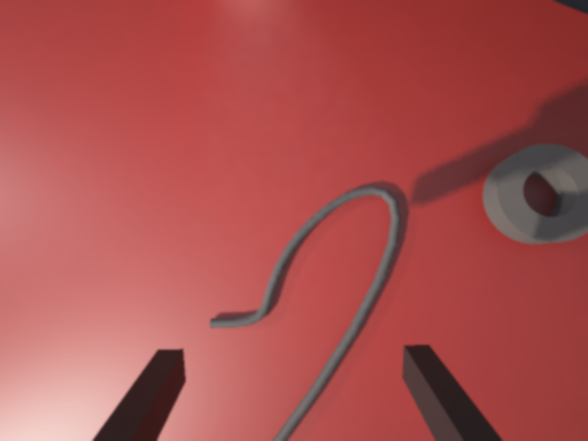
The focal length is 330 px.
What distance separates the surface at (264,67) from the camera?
Approximately 25.5 centimetres
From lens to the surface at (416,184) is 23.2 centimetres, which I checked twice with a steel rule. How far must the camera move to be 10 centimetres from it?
13.2 centimetres
